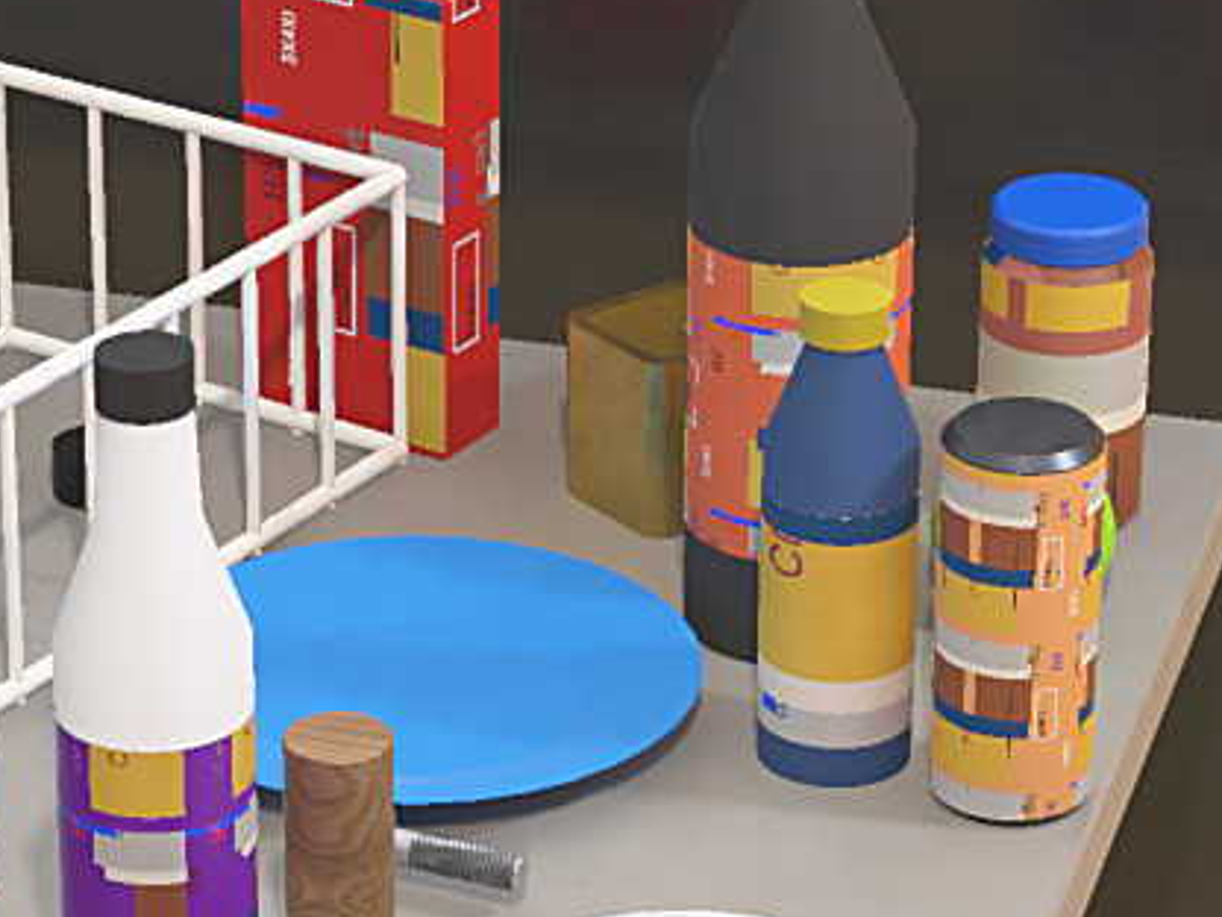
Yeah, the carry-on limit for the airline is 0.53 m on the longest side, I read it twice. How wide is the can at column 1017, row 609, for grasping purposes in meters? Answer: 0.05 m.
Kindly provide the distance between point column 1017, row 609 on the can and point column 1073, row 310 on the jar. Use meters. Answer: 0.21 m.
